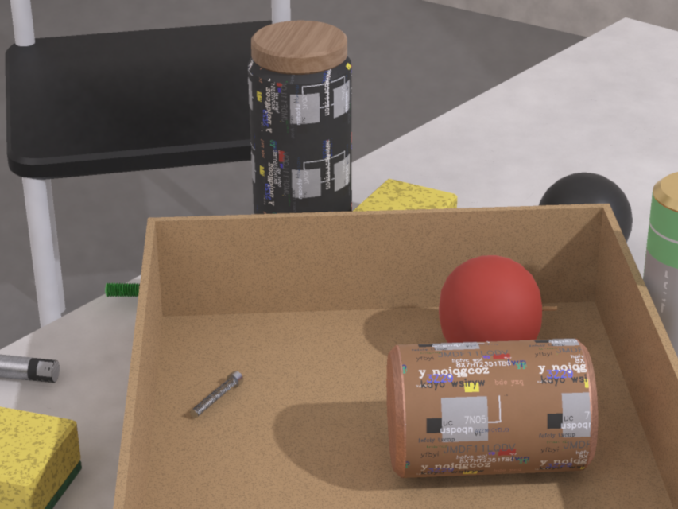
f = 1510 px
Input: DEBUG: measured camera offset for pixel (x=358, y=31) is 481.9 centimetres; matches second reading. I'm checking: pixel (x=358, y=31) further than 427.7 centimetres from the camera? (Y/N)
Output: Y
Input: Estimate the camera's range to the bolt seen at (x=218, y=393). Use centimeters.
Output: The camera is 126.4 centimetres from the bolt seen at (x=218, y=393).
